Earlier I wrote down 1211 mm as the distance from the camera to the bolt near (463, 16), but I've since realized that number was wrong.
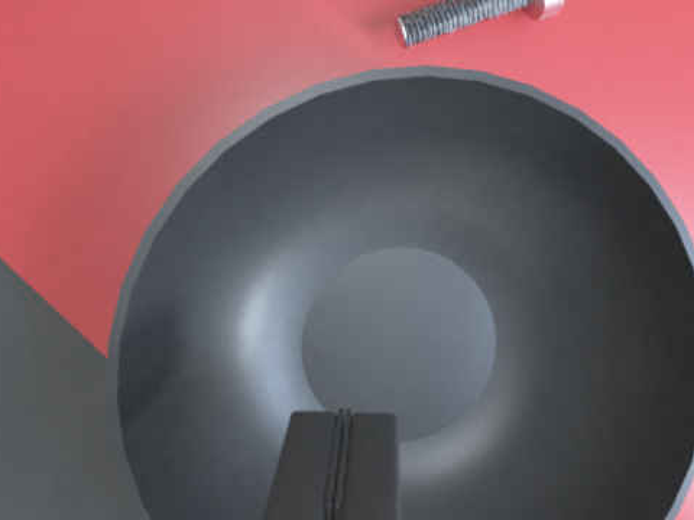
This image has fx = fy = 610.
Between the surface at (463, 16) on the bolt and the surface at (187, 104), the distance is 103 mm.
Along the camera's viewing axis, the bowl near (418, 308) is 230 mm out.
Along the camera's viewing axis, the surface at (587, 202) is 202 mm out.
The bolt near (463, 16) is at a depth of 213 mm.
